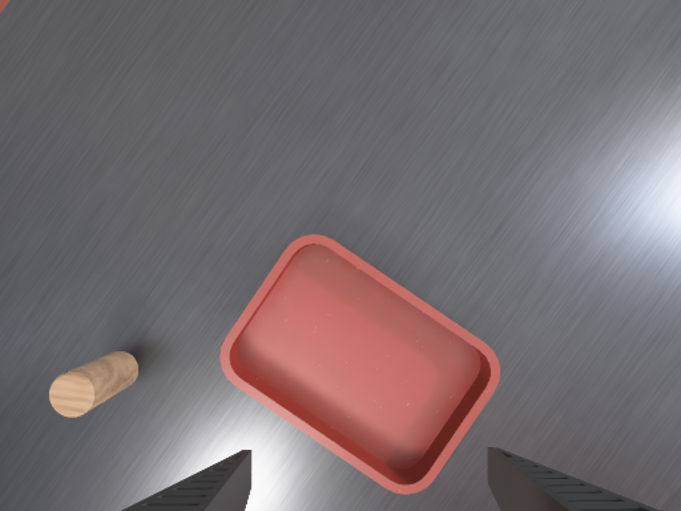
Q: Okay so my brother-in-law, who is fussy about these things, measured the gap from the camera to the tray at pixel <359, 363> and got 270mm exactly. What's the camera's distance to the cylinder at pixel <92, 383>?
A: 225mm
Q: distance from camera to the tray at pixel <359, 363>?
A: 270mm
